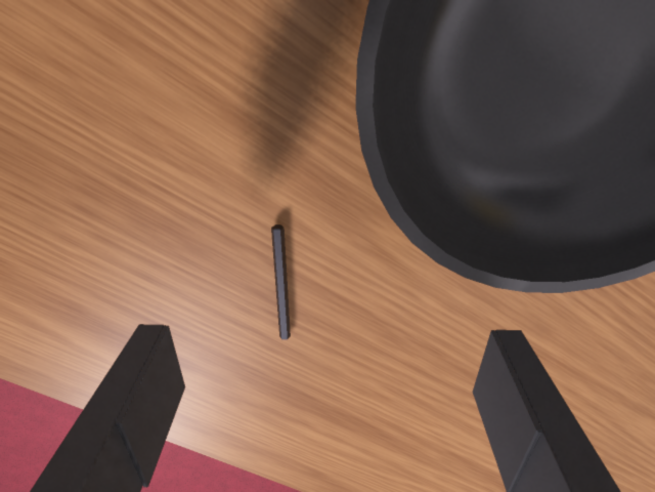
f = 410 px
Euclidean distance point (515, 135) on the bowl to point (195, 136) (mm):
77
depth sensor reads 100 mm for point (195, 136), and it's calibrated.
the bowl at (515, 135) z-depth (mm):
95
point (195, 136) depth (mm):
100
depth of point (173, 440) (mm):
162
